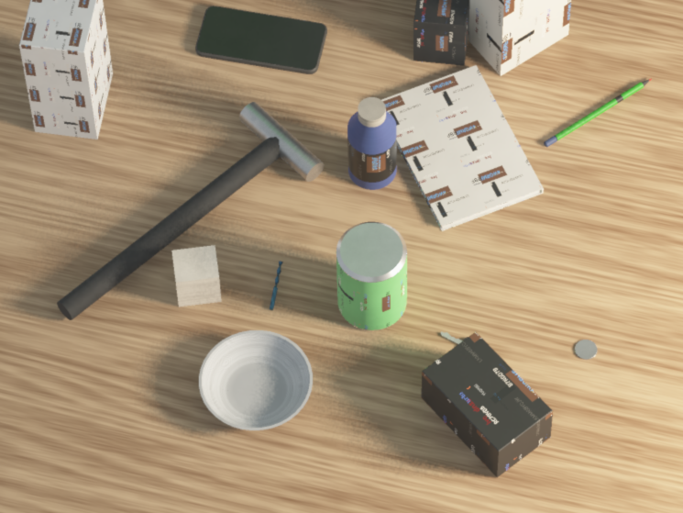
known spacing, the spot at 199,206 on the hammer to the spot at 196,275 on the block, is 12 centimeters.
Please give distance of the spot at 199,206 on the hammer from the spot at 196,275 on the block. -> 12 centimeters
